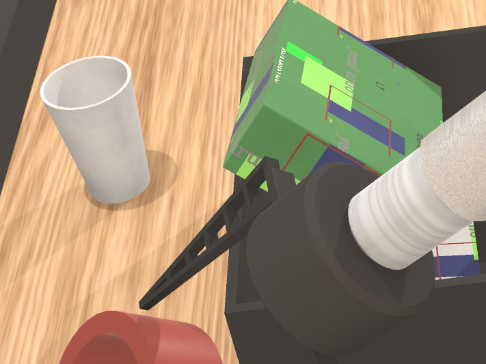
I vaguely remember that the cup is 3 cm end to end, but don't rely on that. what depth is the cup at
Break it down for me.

True size ≈ 12.8 cm
Endpoints: (74, 60), (140, 193)
Apparent size = sqrt((140 - 74)^2 + (193 - 60)^2) = 148 px
Focal length ≈ 1300 px
Distance = focal length * true size / apparent size = 1300 * 12.8 / 148 = 112.4 cm
